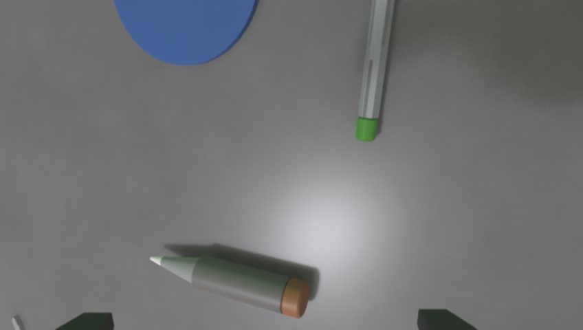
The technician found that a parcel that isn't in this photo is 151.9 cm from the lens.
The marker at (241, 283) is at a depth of 20.4 cm.
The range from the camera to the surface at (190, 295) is 24.2 cm.
